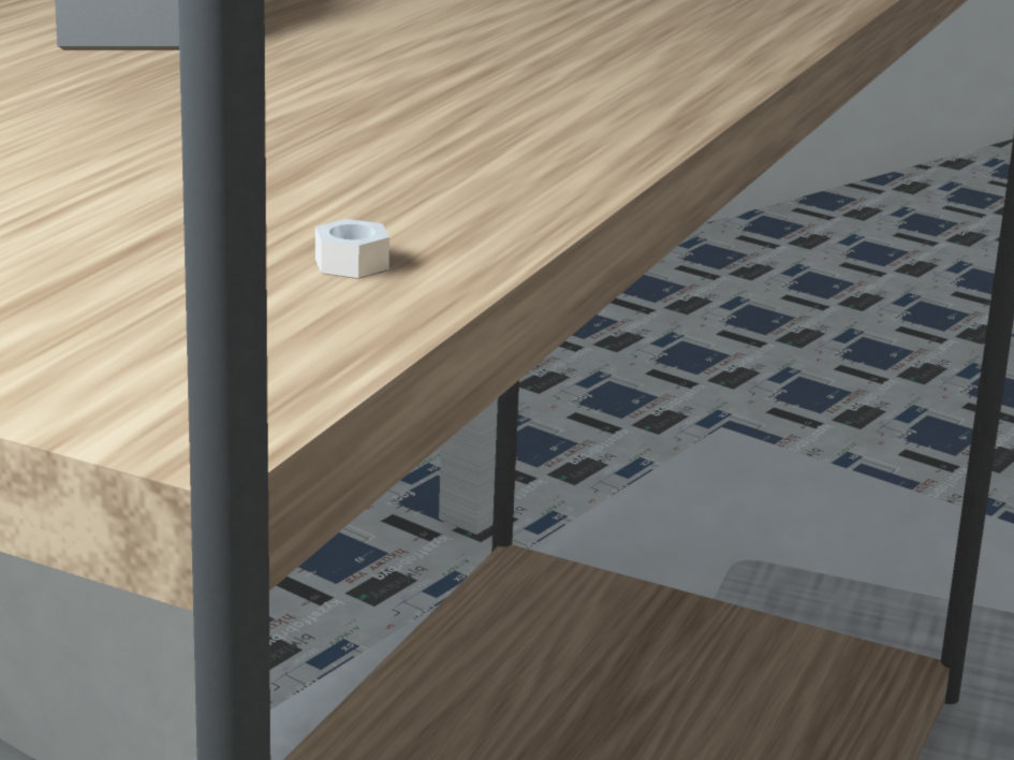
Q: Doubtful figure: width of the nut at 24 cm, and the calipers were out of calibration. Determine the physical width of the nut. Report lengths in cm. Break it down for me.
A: Distance from the camera ≈ 26.7 cm
Opposite edges: (316, 249), (388, 249)
Size in the image = 388 - 316 = 72 px
Focal length ≈ 1930 px
Physical size = distance from the camera · size in the image / focal length = 26.7 · 72 / 1930 = 1.0 cm
